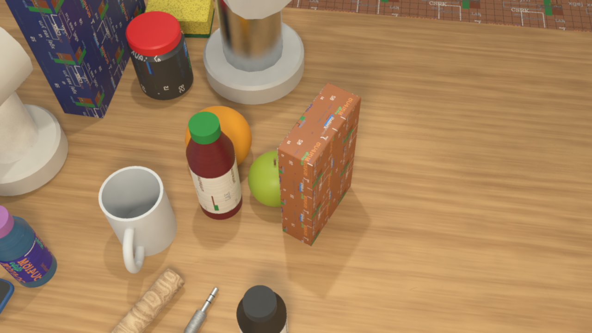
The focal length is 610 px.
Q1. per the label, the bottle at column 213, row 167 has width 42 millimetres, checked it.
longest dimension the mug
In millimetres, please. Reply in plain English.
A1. 91 millimetres.

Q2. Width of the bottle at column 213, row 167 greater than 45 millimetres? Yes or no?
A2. No

